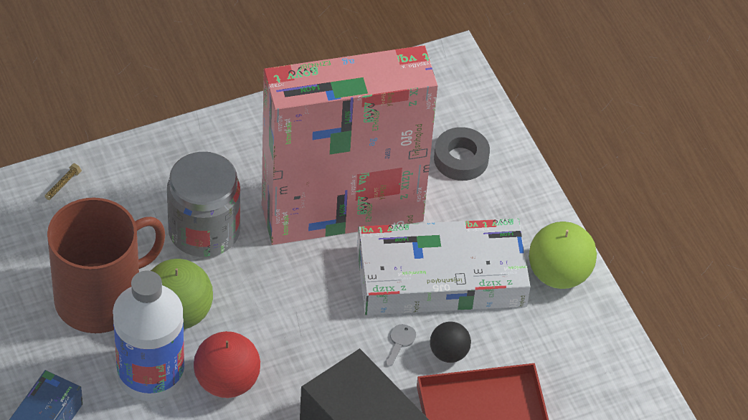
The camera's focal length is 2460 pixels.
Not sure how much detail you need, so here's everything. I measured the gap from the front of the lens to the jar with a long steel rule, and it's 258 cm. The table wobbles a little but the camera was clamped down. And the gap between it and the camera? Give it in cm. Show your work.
Distance ≈ 258.0 cm, as given
Answer: 258.0 cm
